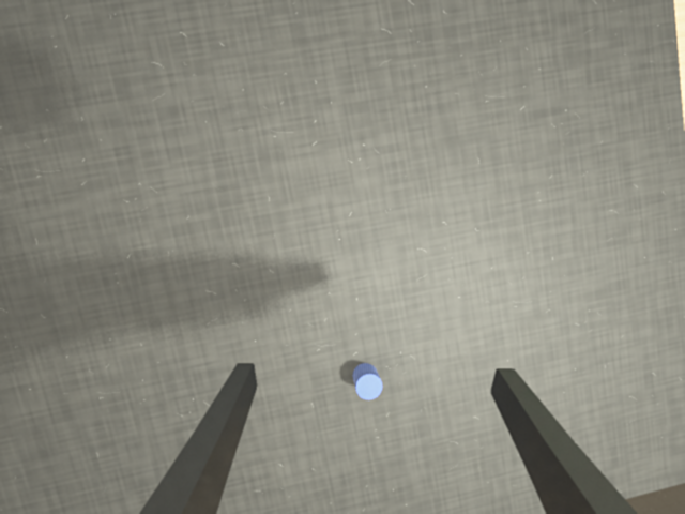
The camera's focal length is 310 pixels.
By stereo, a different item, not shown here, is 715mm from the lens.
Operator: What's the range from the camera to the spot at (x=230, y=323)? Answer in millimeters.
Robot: About 239mm.
